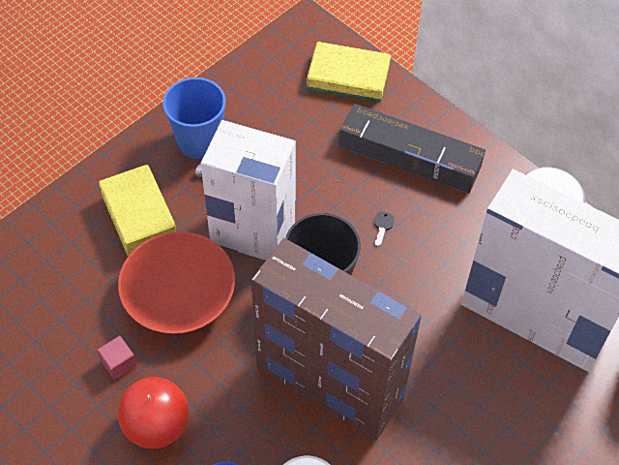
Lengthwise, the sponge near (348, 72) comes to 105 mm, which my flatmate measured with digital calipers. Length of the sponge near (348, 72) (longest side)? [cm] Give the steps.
Real size: about 10.5 cm (given)
No estimate is needed, so the answer is 10.5 cm.
